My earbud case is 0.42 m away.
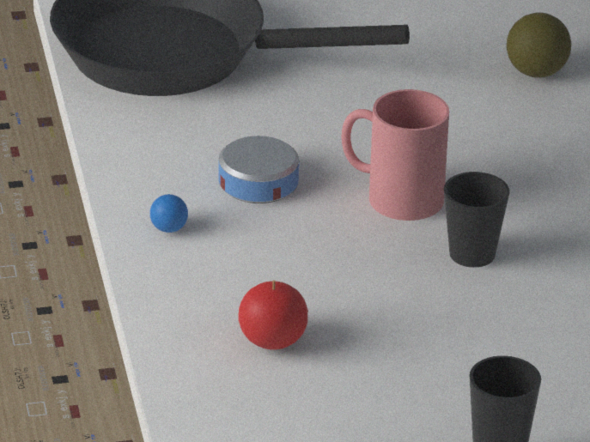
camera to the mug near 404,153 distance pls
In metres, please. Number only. 3.2
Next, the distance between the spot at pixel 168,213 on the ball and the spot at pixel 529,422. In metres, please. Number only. 0.52
